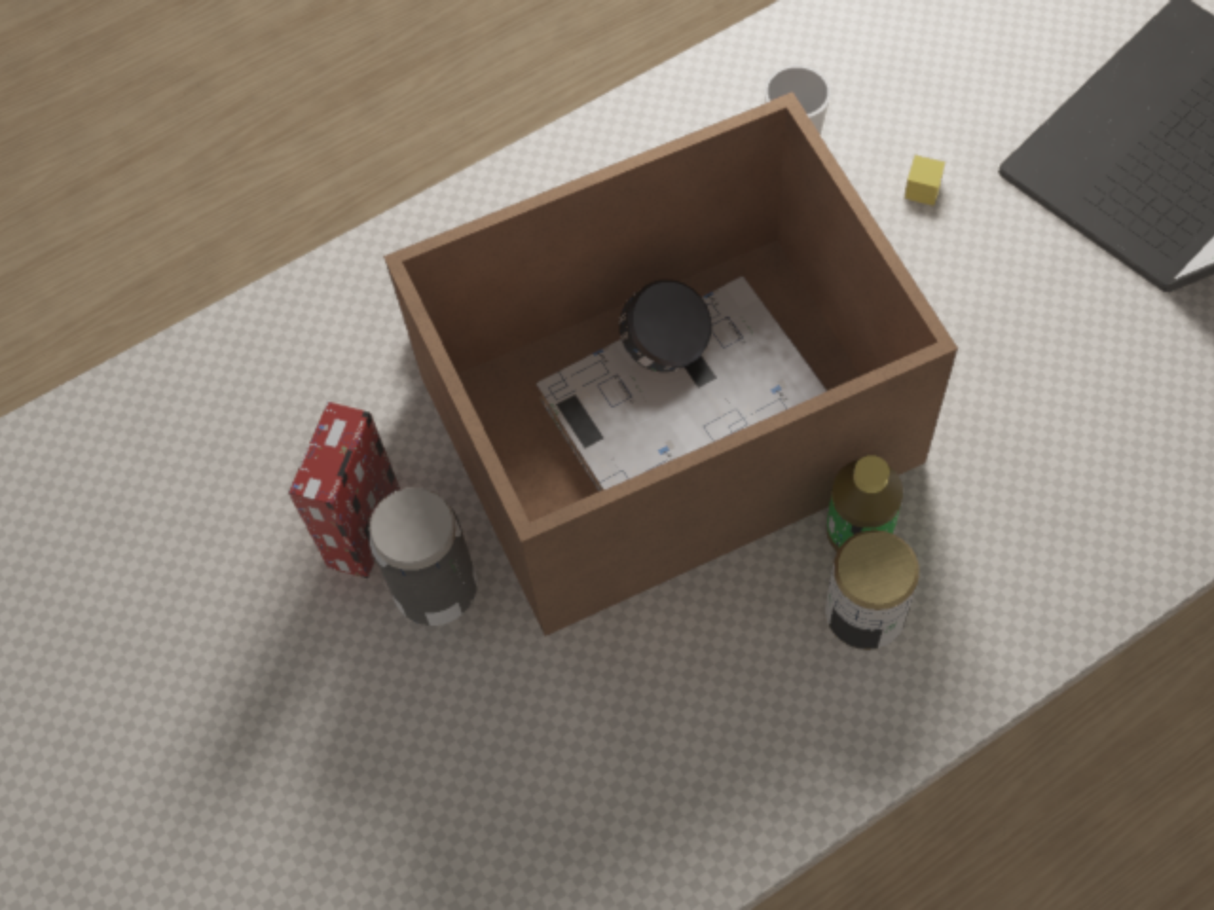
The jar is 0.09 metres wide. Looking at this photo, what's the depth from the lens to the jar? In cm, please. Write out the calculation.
Actual span = 9.0 cm, as given
Edge pixels: (382, 570), (465, 542)
Span in pixels = √((465 − 382)² + (570 − 542)²) = 88 px
Focal length ≈ 1650 px
Distance = focal length × actual span / span in pixels = 1650 × 9.0 / 88 = 168.8 cm
